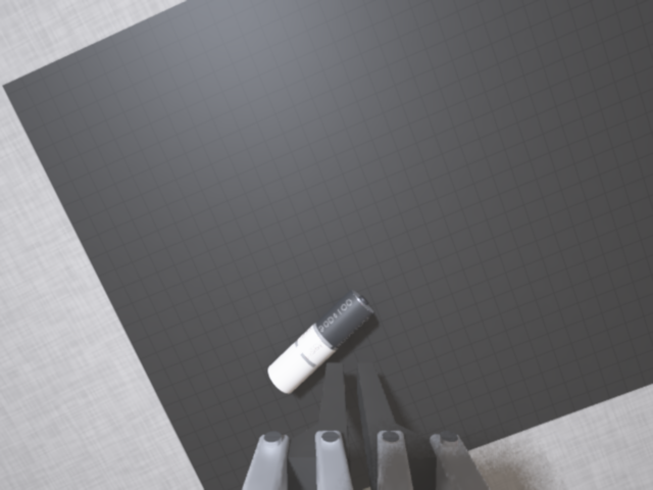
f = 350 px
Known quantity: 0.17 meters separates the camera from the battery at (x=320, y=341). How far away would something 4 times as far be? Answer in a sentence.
That would be 0.68 meters.
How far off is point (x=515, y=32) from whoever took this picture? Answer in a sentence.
The distance from the camera to point (x=515, y=32) is 0.168 meters.
